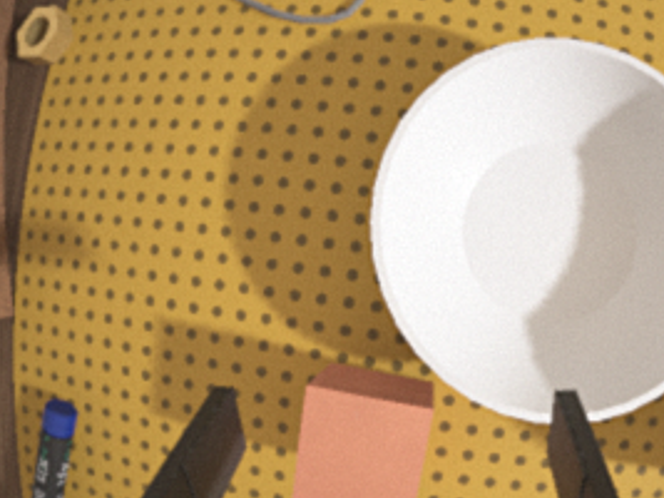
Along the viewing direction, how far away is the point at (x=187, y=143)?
21.5 centimeters or so.
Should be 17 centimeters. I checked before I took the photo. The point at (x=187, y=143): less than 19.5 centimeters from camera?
yes
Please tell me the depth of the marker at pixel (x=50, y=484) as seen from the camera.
The camera is 16.6 centimeters from the marker at pixel (x=50, y=484).
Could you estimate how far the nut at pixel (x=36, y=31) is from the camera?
Depth: 18 centimeters.
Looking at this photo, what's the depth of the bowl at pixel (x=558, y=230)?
That's 14.3 centimeters.
